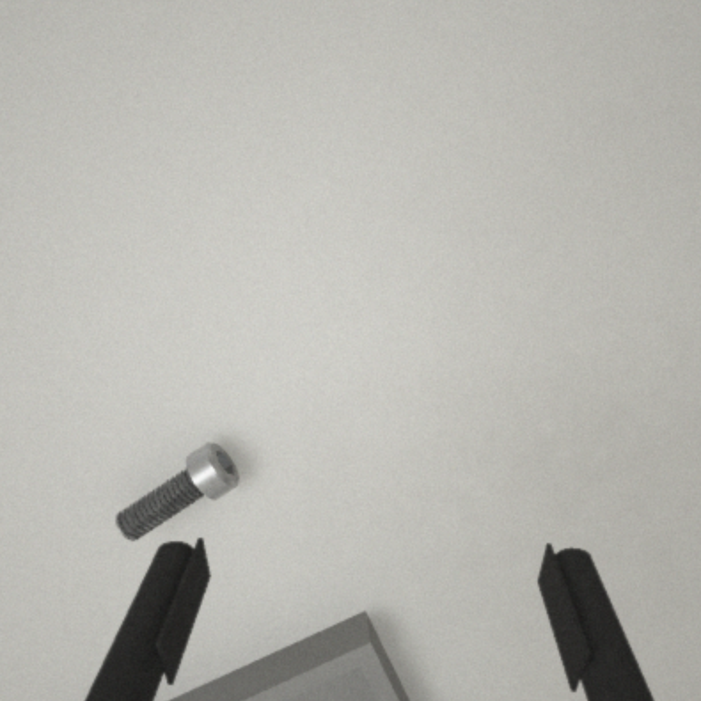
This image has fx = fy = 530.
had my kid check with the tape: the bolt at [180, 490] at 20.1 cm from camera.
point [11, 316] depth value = 20.5 cm
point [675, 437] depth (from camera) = 22.7 cm
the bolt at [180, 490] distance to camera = 20.1 cm
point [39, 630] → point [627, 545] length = 26 cm
